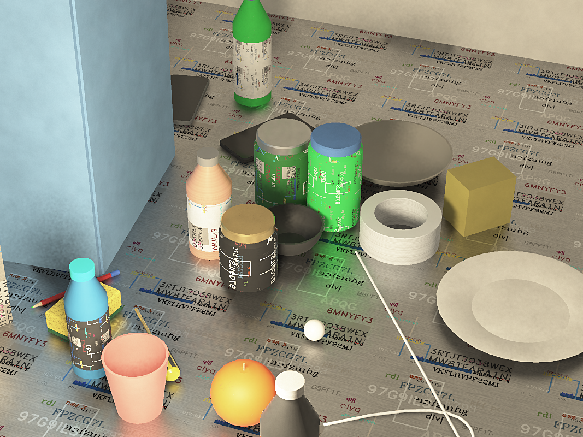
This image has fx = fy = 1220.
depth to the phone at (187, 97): 206 cm
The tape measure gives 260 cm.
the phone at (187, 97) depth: 260 cm
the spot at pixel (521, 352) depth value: 197 cm
